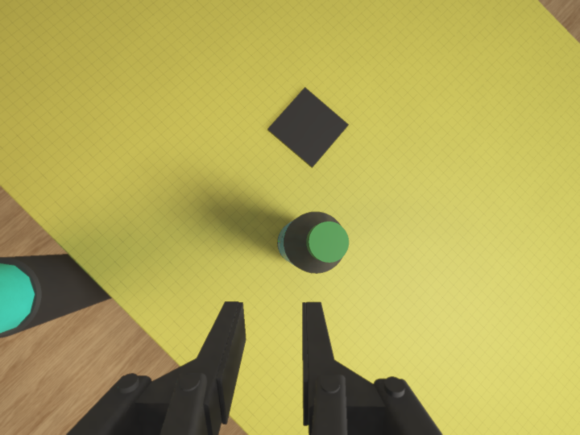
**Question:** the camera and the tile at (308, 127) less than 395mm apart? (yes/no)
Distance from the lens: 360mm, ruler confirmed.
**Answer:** yes

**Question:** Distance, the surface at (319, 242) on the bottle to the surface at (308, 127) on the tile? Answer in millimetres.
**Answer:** approx. 201mm

